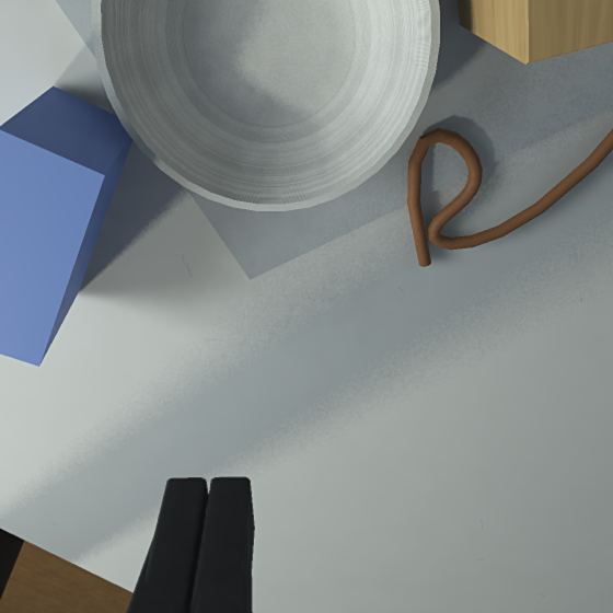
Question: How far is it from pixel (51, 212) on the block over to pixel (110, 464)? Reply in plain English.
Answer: I get 20.3 centimeters.

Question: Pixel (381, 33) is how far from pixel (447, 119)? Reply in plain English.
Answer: Roughly 4.8 centimeters in a straight line.

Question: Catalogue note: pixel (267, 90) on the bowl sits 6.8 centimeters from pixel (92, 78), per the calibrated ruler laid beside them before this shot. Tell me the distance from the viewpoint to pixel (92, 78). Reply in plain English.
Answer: Depth: 21.8 centimeters.

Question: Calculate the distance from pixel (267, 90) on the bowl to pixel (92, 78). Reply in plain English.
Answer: It's 6.8 centimeters, as stated.

